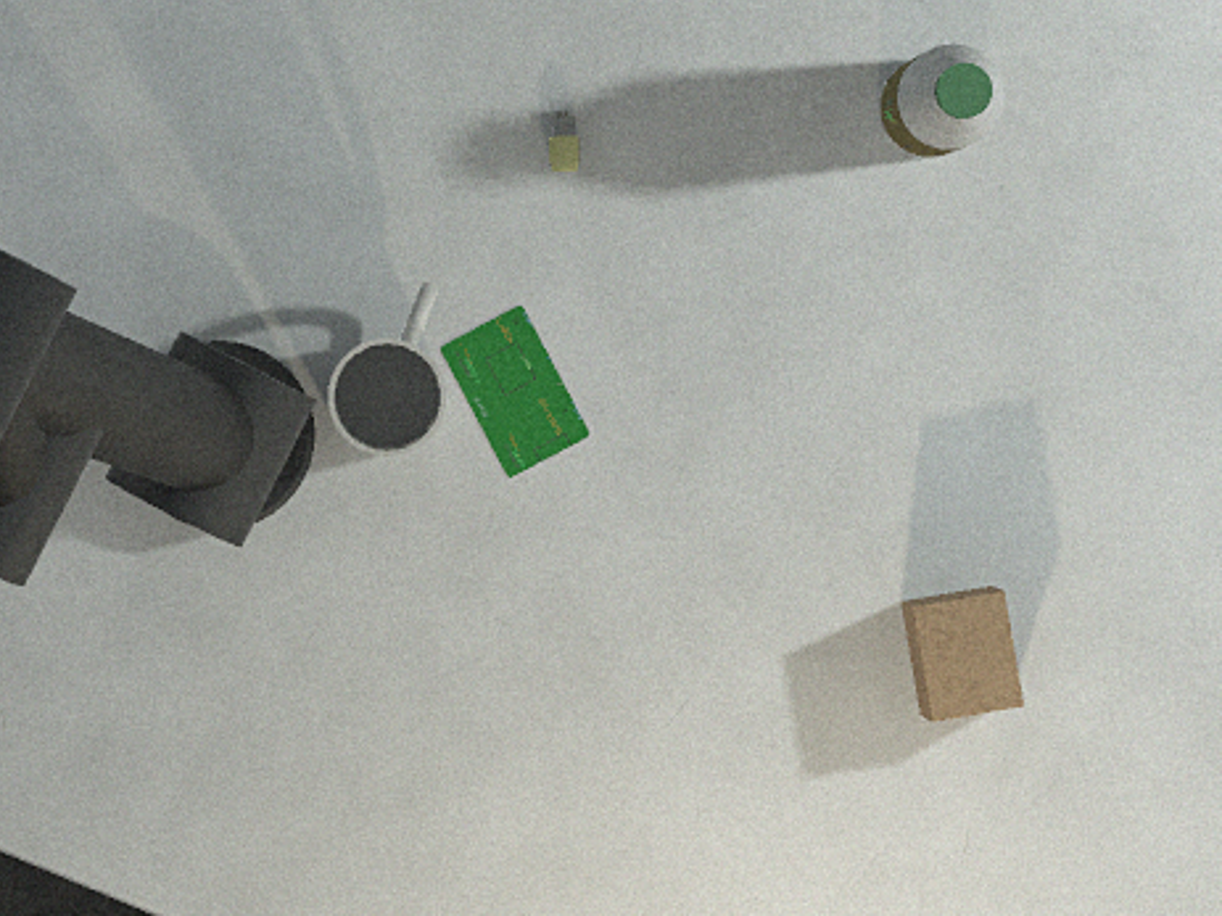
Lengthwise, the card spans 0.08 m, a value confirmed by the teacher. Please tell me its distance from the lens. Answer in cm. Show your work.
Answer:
True size ≈ 8.0 cm (your figure)
Edges: (481, 327), (549, 456)
Size in the image = √((549 - 481)² + (456 - 327)²) = 146 px
Focal length ≈ 4900 px
Depth = focal length · true size / size in the image = 4900 · 8.0 / 146 = 268.5 cm
